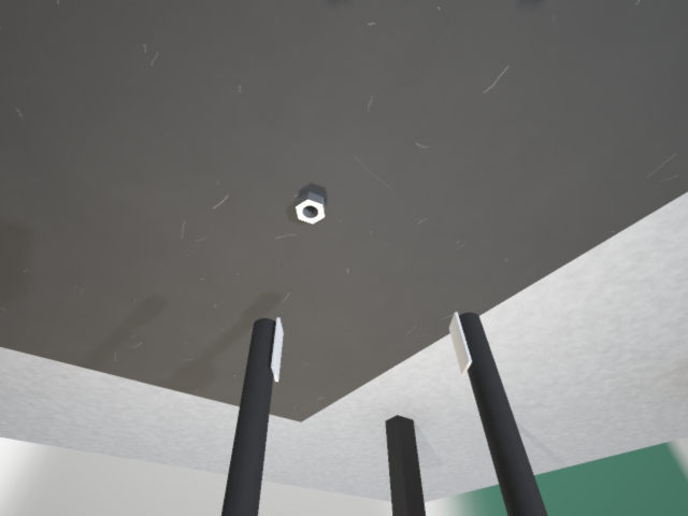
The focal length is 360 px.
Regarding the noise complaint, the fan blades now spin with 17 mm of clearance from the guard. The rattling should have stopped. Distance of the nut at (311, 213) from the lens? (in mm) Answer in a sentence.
The nut at (311, 213) is at a depth of 230 mm.

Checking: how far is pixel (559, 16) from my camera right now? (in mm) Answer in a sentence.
Along the camera's viewing axis, pixel (559, 16) is 157 mm out.

